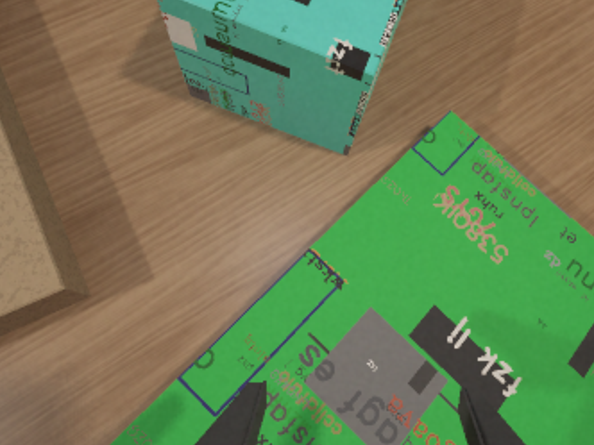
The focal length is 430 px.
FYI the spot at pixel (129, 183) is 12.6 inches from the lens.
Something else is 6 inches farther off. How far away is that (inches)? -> 18.6 inches
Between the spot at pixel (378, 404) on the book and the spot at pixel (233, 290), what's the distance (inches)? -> 4.7 inches
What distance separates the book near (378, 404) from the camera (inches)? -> 9.9 inches
